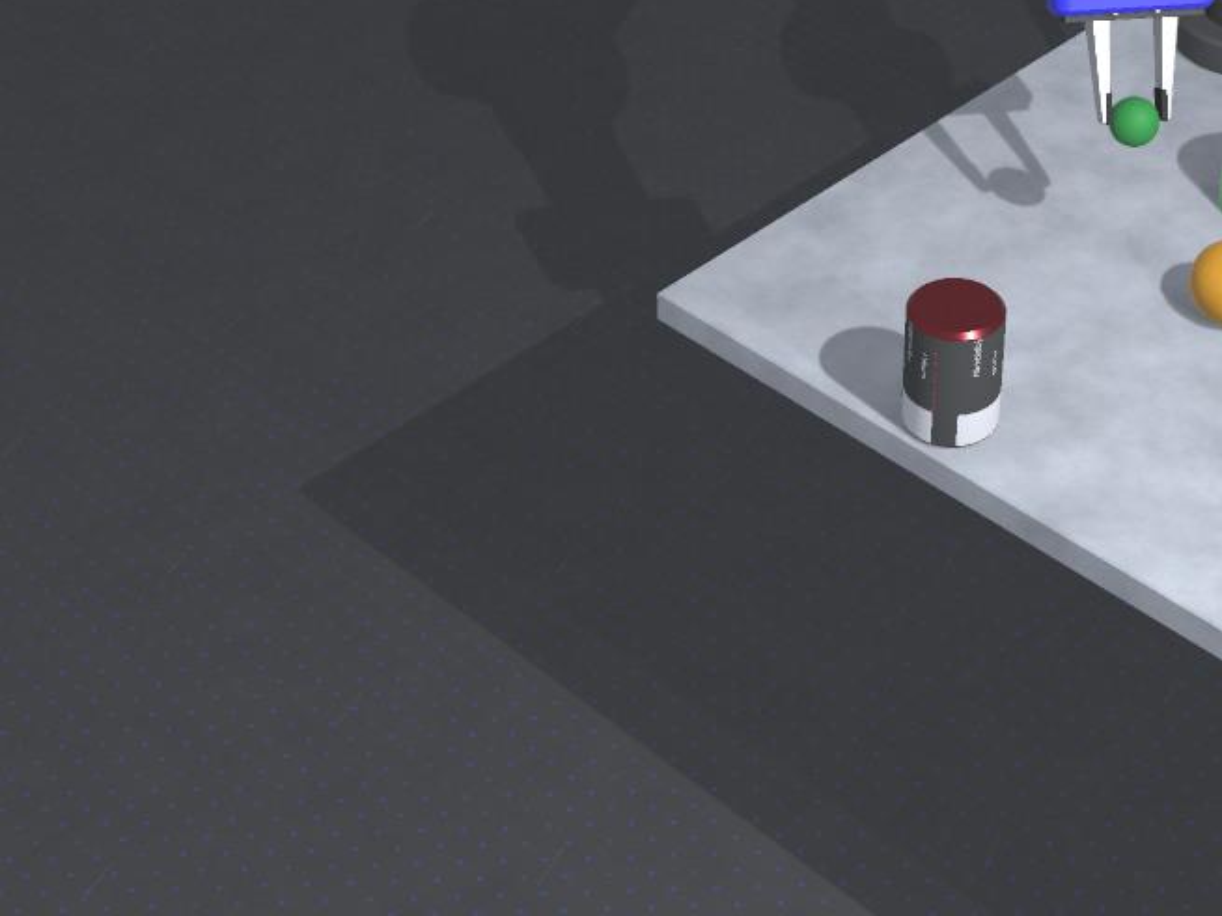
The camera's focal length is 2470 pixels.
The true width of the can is 0.07 meters.
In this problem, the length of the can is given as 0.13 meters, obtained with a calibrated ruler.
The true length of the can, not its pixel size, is 0.13 meters.
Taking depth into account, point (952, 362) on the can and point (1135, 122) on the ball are 0.27 meters apart.
